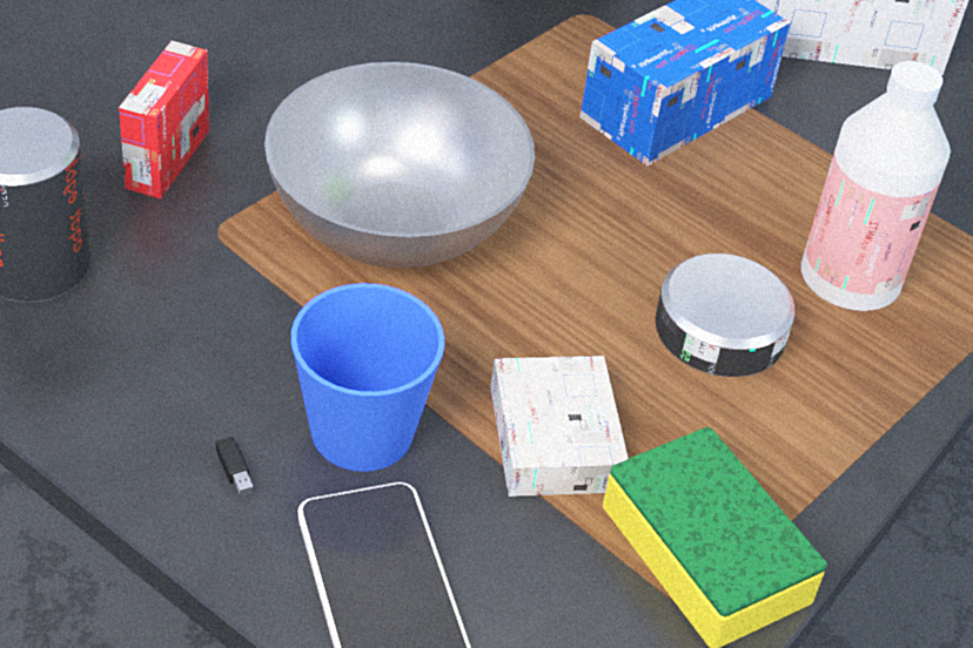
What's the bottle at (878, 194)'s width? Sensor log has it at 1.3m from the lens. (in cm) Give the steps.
Depth ≈ 130.0 cm, as given
Endpoints: (830, 167), (932, 201)
Size in the image = √((932 - 830)² + (201 - 167)²) = 108 px
Focal length ≈ 1660 px
Real size = depth · size in the image / focal length = 130.0 · 108 / 1660 = 8.5 cm
